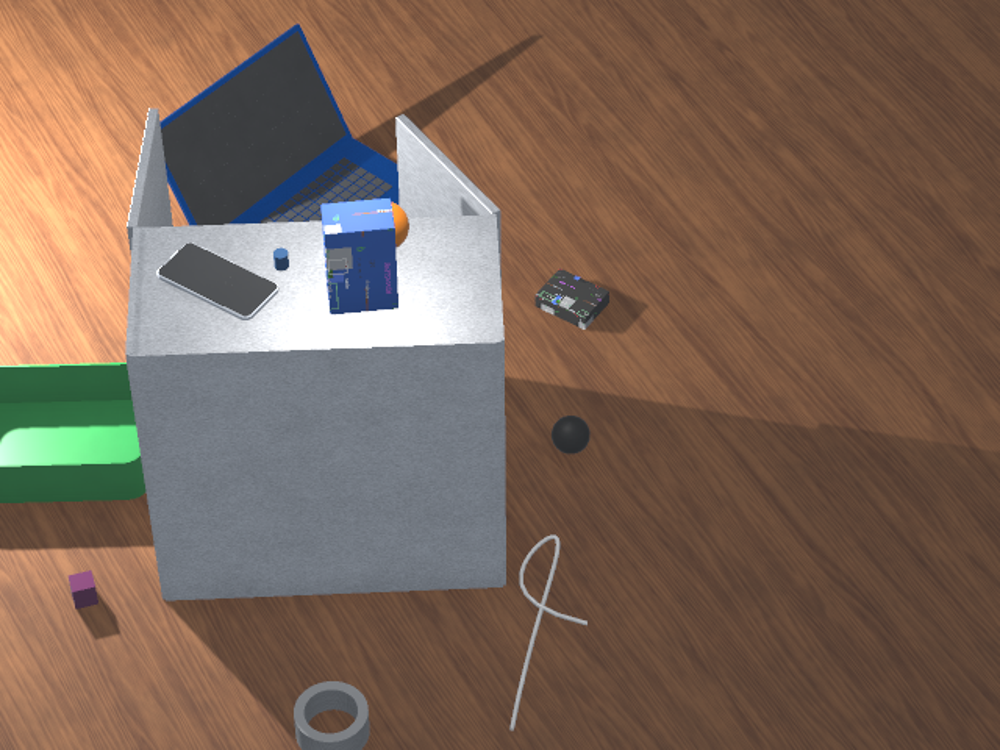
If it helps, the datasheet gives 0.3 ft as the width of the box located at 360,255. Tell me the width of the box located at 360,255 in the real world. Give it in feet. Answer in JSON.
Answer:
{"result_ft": 0.3}
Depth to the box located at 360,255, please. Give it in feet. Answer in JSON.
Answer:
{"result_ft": 12.1}
